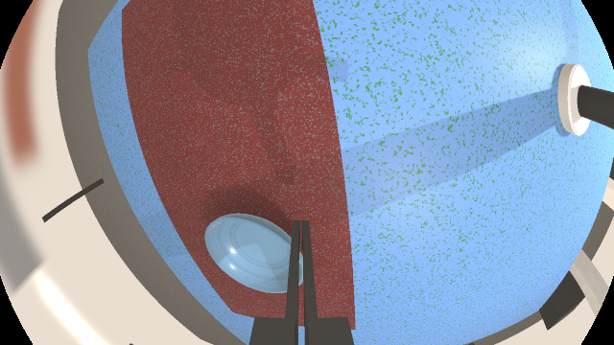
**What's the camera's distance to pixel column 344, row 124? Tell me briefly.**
Looks like 16.6 centimetres.

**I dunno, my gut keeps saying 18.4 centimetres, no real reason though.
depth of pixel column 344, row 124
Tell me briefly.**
16.6 centimetres from the camera.

